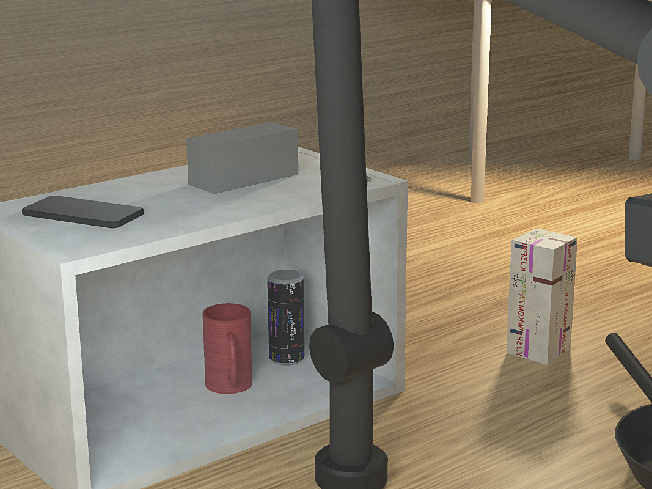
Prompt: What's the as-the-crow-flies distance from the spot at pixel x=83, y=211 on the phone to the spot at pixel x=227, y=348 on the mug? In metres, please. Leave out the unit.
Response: 0.307

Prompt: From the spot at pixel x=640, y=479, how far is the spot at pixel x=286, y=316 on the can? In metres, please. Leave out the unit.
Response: 0.552

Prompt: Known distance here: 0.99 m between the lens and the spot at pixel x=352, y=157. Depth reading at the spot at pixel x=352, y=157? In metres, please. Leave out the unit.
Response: 0.99

